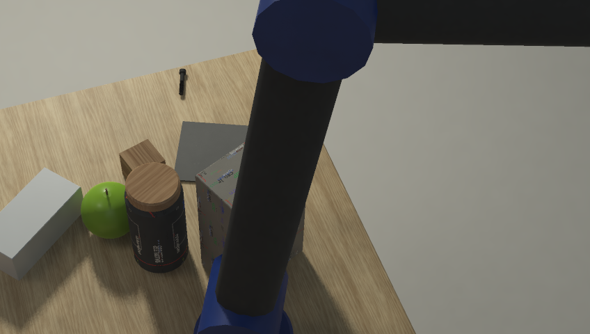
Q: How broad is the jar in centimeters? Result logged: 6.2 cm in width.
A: 6.2 centimetres
